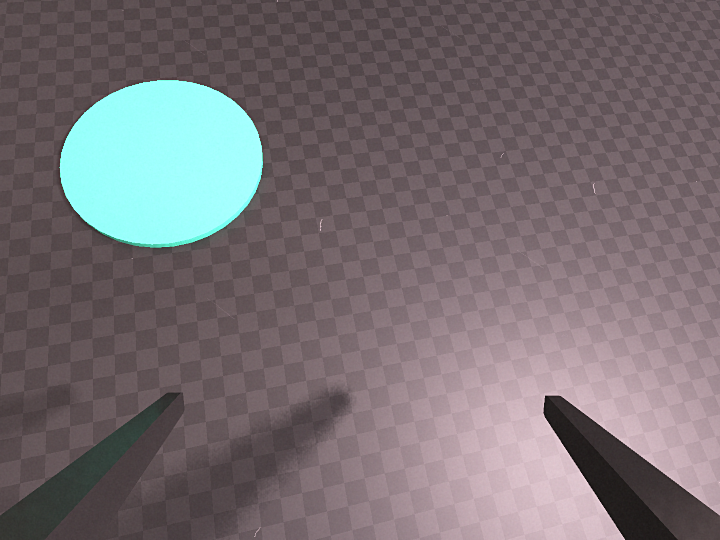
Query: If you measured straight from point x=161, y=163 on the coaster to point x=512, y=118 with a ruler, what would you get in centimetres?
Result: 19.8
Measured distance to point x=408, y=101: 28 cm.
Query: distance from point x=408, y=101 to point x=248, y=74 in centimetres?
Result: 10.1
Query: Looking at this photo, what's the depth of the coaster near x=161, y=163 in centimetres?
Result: 24
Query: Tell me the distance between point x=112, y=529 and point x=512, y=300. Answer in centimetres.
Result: 21.6
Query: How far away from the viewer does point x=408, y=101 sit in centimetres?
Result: 28
